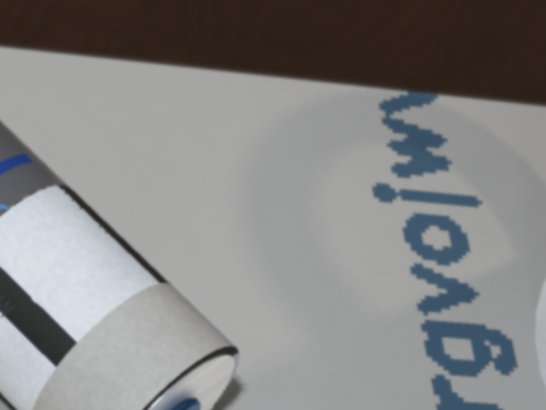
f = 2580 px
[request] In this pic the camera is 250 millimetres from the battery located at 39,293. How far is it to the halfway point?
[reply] It works out to 125 millimetres.
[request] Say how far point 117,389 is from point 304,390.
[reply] 34 millimetres
